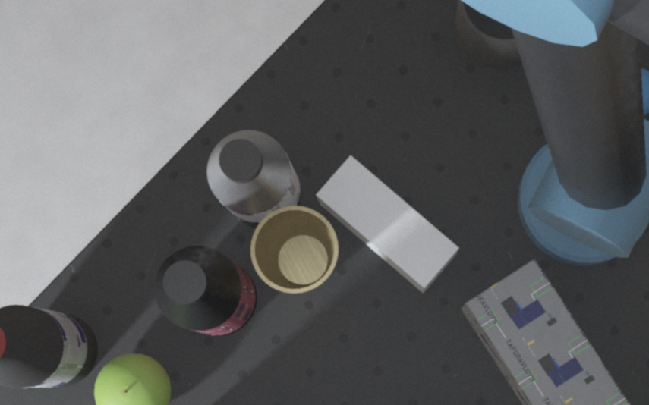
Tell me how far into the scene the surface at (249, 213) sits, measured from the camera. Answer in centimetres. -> Approximately 103.9 cm.
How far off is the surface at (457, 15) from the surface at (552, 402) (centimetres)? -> Approximately 32 cm.
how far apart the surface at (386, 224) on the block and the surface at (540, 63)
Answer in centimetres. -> Approximately 41.7 cm.
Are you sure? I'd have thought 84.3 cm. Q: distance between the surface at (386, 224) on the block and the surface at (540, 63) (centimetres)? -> Approximately 41.7 cm.
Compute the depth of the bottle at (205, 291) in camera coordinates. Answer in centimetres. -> Approximately 96.4 cm.
